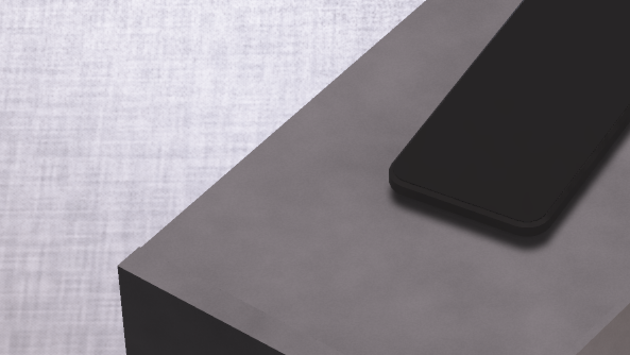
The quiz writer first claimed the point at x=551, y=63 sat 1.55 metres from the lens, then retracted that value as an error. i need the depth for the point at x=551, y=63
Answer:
Its depth is about 2.07 metres.
